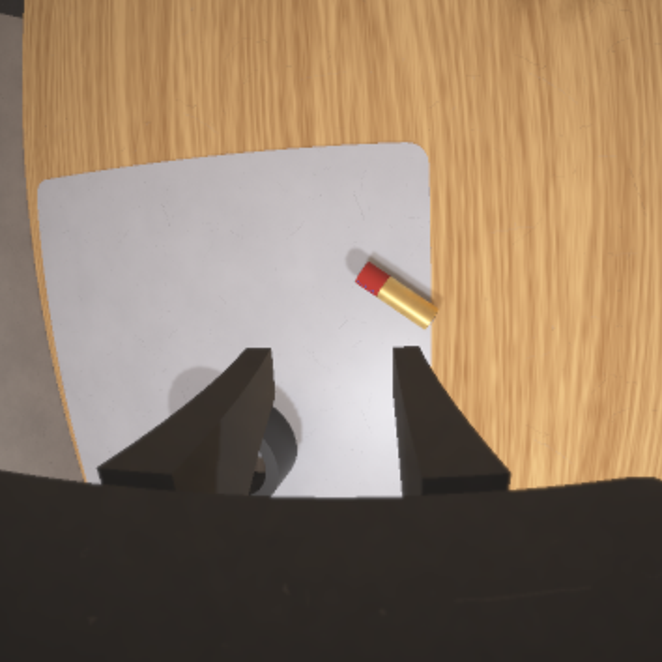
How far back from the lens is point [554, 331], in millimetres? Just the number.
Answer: 402
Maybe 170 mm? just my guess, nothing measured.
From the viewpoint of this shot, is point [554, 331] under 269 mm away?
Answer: No
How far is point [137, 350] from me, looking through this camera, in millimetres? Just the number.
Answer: 542
